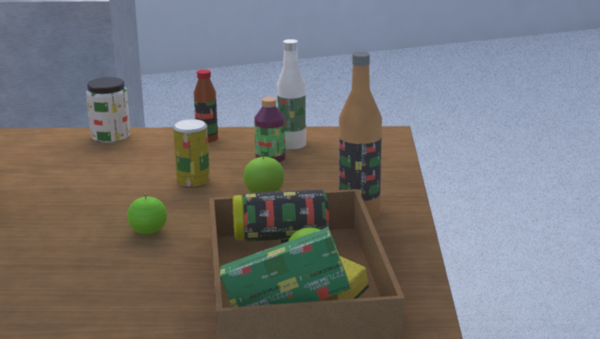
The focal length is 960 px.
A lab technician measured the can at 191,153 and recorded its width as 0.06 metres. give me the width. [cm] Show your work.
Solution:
Real size: about 6.0 cm (given)
There's nothing to calculate: the width is 6.0 cm.
